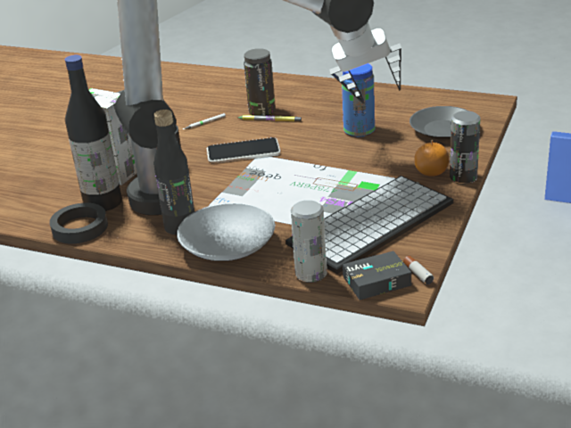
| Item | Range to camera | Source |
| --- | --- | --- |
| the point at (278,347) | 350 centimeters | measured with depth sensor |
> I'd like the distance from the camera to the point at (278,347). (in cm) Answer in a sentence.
Along the camera's viewing axis, the point at (278,347) is 350 centimeters out.
